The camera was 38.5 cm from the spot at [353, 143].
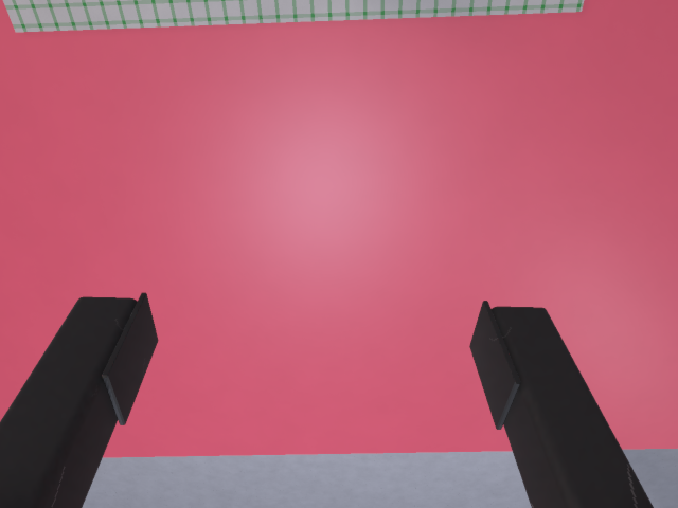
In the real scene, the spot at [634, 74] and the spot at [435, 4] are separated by 15.7 cm, point to point.
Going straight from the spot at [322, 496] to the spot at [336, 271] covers 205.2 cm.
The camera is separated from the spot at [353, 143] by 38.5 cm.
